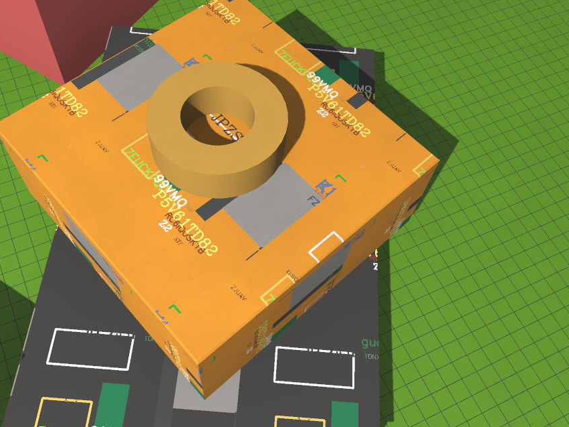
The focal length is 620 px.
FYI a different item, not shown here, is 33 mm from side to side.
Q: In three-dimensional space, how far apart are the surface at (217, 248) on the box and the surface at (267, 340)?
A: about 61 mm
